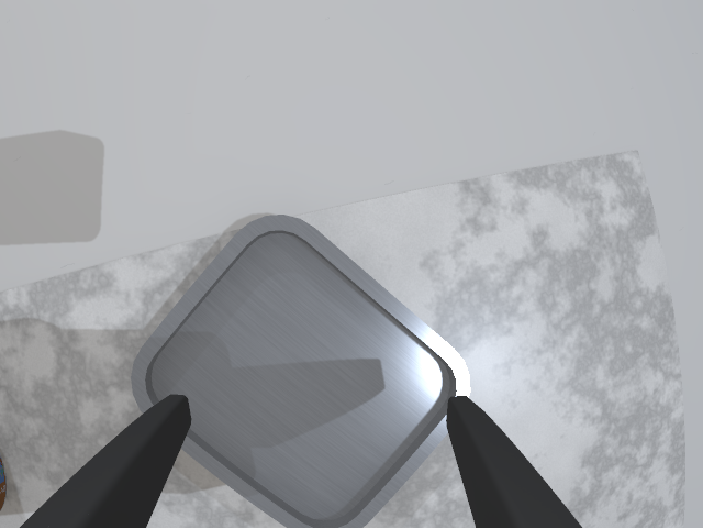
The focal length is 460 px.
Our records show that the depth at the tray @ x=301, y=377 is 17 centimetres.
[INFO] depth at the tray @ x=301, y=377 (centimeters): 17
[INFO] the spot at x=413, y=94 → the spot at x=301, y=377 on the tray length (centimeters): 12.6
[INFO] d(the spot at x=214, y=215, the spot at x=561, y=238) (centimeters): 14.9
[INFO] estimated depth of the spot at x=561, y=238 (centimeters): 19.2
